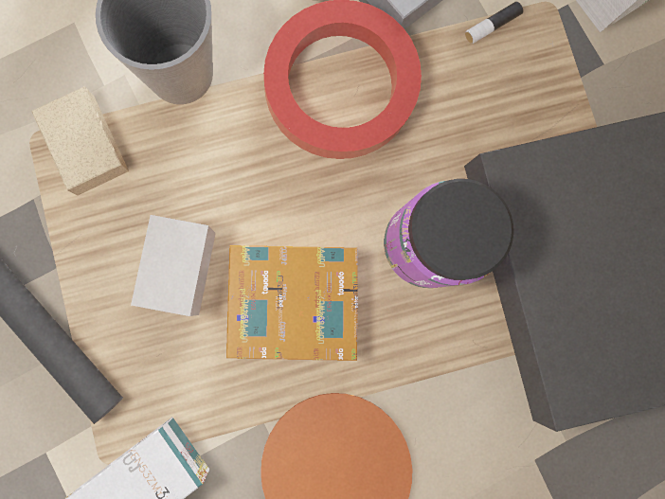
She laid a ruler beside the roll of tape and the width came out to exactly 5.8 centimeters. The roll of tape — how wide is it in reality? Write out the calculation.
Real span = 5.8 cm, as given
So the width is 5.8 cm.
